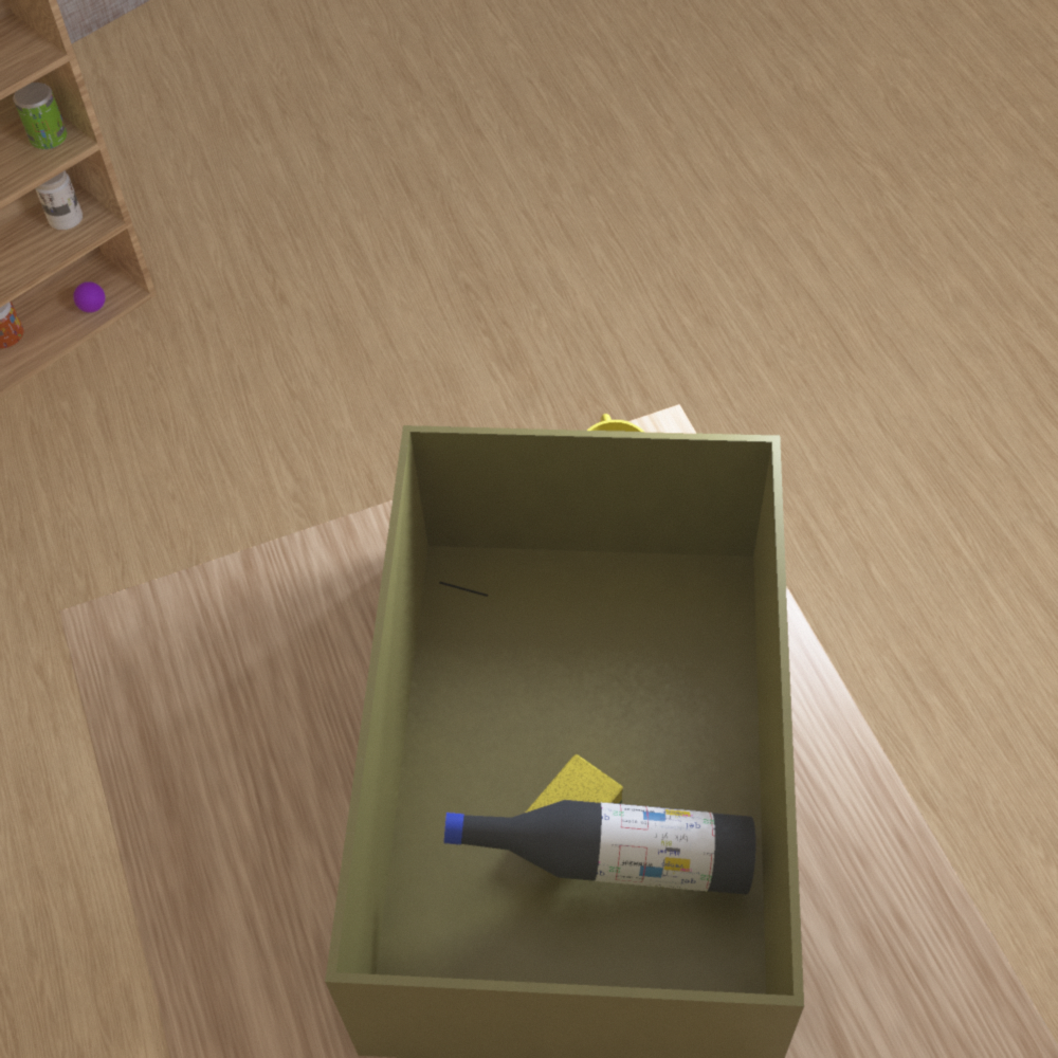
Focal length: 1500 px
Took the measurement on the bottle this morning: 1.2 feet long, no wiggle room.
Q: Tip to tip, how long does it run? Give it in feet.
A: 1.2
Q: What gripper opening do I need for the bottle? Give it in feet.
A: 0.3
